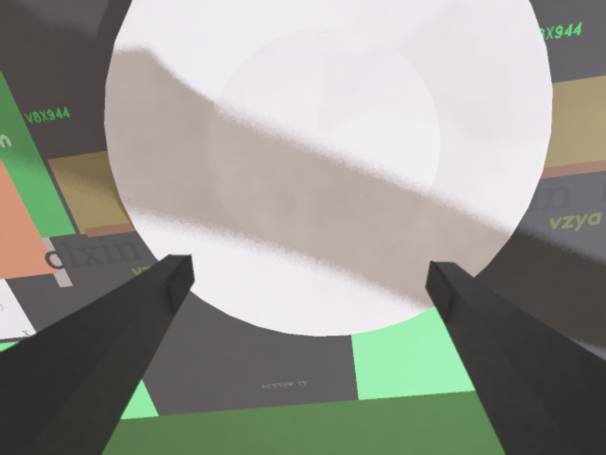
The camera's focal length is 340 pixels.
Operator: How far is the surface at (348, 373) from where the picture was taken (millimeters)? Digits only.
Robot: 277
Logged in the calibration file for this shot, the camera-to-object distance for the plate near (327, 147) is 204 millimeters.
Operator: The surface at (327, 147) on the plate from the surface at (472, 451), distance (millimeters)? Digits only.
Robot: 1737
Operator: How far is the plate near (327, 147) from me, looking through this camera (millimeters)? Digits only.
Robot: 204
